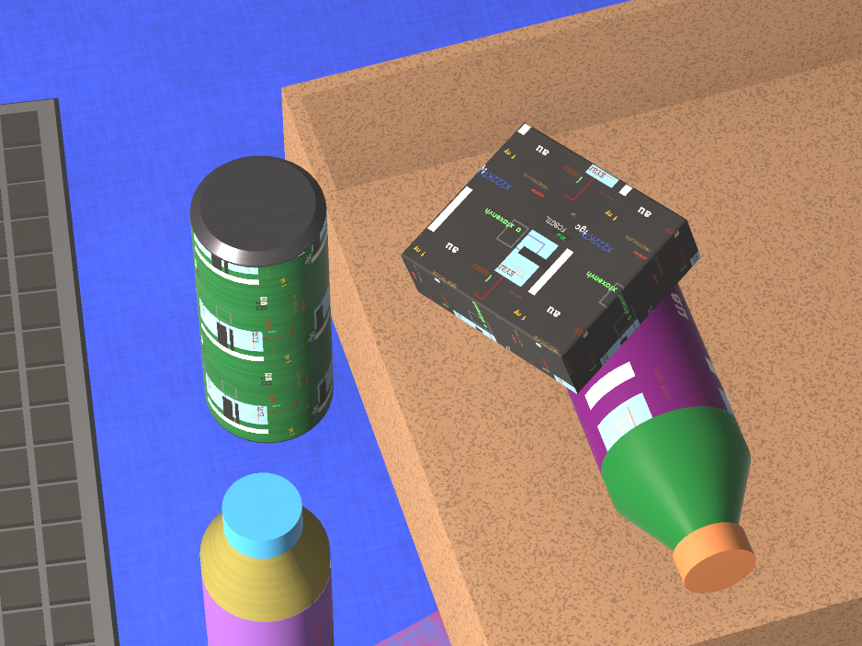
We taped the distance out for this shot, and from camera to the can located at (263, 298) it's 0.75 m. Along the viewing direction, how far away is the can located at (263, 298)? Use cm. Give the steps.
Distance = 75.0 cm (given)
No estimate is needed, so the answer is 75.0 cm.
